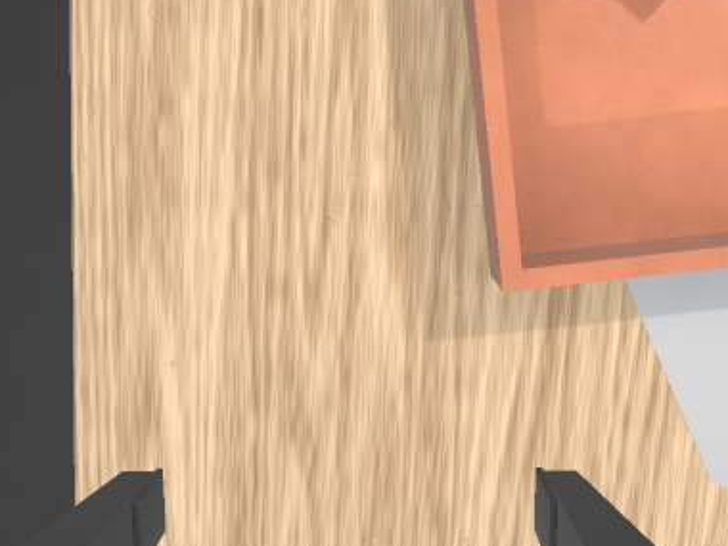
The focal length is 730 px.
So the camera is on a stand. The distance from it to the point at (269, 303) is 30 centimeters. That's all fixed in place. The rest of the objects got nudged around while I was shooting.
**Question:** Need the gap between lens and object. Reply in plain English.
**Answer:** The distance between the lens and the point at (269, 303) is 30 centimeters.

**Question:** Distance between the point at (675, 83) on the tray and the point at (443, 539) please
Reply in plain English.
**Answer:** The Euclidean distance from the point at (675, 83) on the tray to the point at (443, 539) measures 20.8 centimeters.

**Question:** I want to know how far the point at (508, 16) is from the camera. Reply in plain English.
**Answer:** The depth of the point at (508, 16) is 27.3 centimeters.

